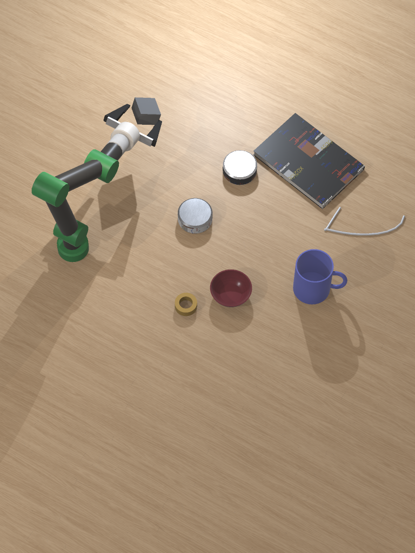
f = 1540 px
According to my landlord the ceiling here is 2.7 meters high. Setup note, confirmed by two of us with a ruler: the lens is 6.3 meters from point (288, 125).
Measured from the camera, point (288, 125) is 6.3 meters away.
